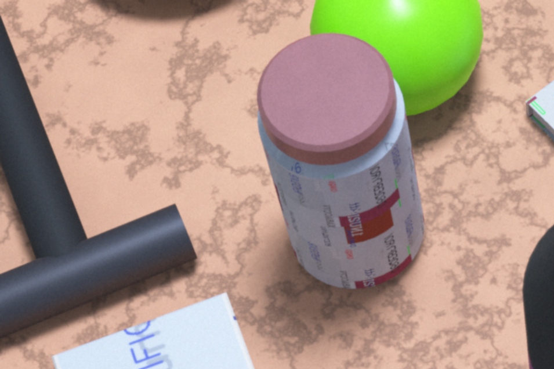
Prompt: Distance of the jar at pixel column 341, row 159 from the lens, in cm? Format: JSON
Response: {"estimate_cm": 90}

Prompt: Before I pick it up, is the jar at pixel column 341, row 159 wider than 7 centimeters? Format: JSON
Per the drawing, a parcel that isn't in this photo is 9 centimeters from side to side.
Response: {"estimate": false}

